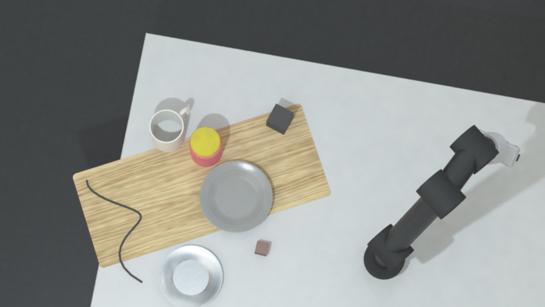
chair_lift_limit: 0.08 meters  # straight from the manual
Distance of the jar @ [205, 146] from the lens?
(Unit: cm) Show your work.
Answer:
Physical span ~ 7.5 cm
Edge pixels: (189, 146), (221, 146)
Span in pixels = 221 - 189 = 32 px
Focal length ~ 1590 px
Distance from the camera = focal length * physical span / span in pixels = 1590 * 7.5 / 32 = 372.7 cm
